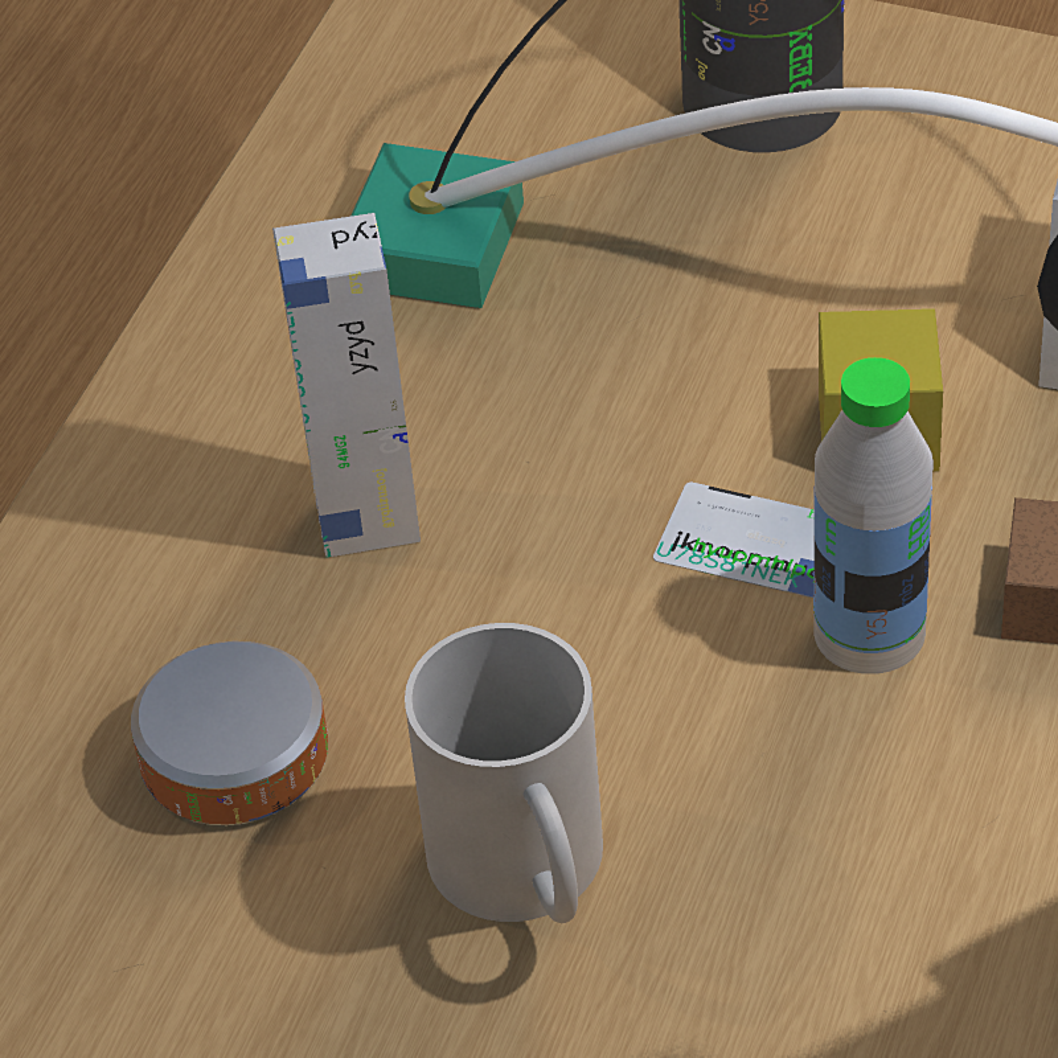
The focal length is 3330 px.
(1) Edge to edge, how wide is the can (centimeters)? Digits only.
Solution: 8
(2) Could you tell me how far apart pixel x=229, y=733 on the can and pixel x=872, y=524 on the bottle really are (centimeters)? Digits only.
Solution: 30
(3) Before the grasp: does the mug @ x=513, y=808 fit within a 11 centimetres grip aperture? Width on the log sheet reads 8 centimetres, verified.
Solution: yes
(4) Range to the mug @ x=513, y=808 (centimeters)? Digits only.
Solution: 147
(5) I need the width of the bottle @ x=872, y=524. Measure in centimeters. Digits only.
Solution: 5
